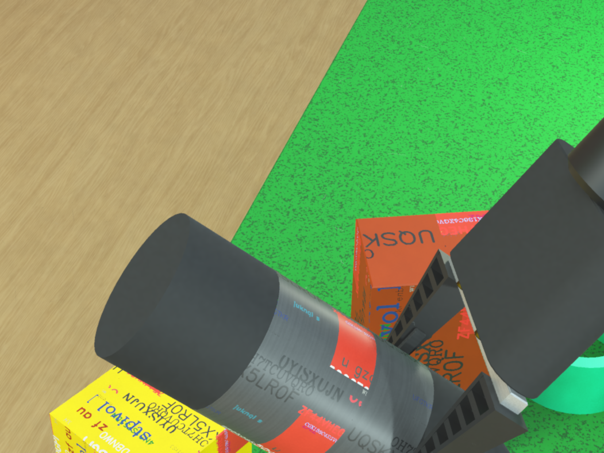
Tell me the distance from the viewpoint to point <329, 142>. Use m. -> 1.136
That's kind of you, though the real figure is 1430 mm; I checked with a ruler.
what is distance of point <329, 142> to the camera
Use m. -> 1.43
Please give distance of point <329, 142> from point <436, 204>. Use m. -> 0.159
